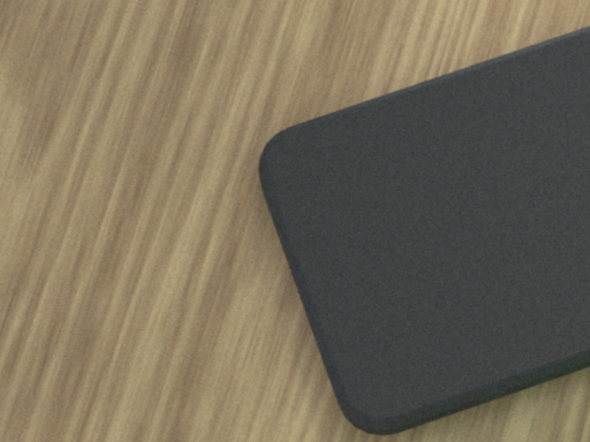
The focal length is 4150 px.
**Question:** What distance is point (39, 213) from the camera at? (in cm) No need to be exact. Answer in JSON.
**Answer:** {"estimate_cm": 88}

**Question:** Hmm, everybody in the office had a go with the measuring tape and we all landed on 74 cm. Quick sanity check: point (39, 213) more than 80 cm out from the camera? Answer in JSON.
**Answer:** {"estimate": false}

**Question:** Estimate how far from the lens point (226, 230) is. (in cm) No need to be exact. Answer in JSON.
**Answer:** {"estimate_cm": 74}

